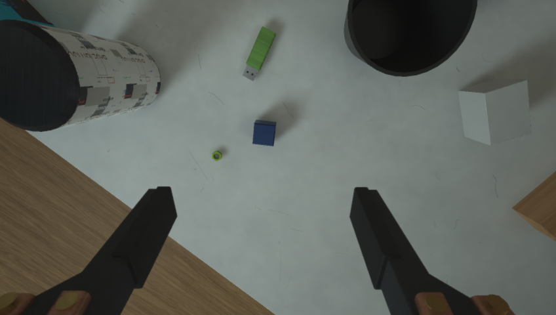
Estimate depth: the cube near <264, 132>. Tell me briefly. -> Close to 269 millimetres.
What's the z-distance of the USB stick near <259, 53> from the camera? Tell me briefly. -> It's about 260 millimetres away.
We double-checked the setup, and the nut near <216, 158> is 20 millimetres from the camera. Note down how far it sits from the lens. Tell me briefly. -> About 298 millimetres, going by the photo. Is 20 millimetres a typo?
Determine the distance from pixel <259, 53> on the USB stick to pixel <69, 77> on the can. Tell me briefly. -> That's roughly 155 millimetres.
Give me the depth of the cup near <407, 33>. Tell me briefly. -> The cup near <407, 33> sits about 253 millimetres away.
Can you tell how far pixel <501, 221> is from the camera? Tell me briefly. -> I'd estimate 315 millimetres.
